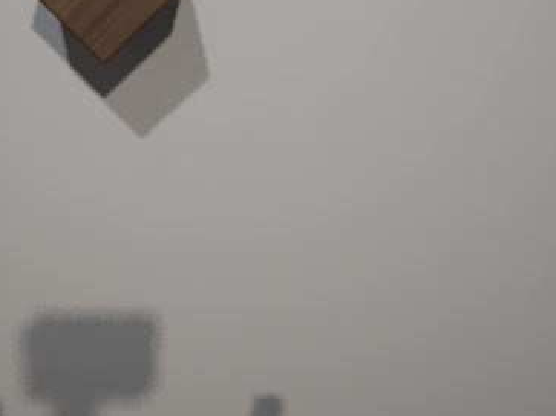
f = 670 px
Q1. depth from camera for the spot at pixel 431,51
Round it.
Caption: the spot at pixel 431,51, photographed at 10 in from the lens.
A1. 10 in.

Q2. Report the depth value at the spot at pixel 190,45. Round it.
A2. Approximately 10 in.

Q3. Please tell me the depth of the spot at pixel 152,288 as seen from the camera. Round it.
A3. Approximately 12 in.

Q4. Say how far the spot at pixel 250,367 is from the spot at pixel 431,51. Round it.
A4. Approximately 6 in.

